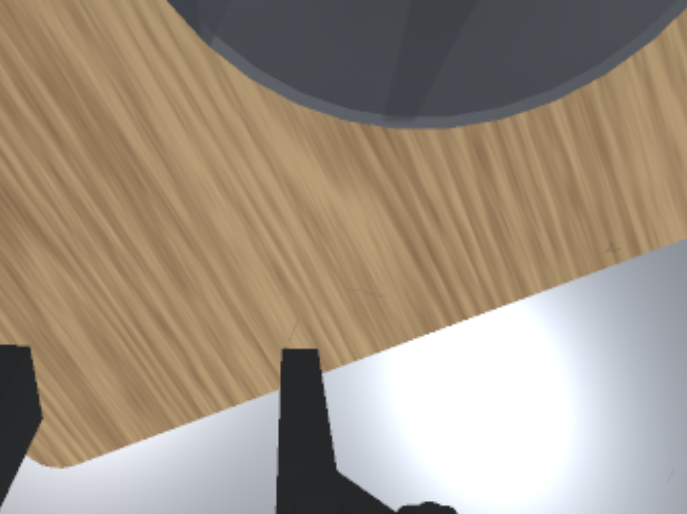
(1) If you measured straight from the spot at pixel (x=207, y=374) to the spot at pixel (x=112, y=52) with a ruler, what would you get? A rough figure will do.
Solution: 11 cm
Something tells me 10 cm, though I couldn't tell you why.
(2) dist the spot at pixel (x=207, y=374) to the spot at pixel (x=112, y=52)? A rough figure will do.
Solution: 11 cm
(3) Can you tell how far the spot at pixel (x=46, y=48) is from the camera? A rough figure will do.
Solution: 18 cm
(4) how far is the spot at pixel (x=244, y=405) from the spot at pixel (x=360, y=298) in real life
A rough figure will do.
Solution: 6 cm
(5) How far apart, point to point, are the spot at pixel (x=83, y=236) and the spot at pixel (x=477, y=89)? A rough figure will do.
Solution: 12 cm
